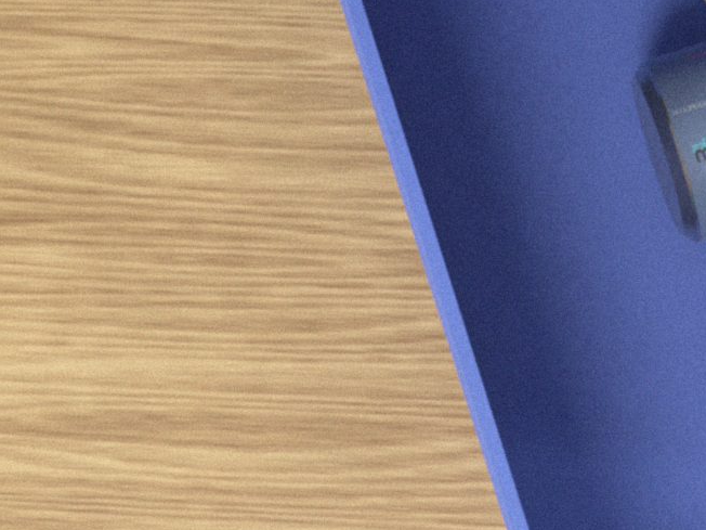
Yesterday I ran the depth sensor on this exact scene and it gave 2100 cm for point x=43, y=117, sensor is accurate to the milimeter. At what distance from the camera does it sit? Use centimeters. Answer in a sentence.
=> That 2100 cm doesn't fit this picture. I'd estimate 122.1 cm.
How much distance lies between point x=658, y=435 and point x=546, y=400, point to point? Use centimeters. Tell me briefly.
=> Approximately 4.2 cm.
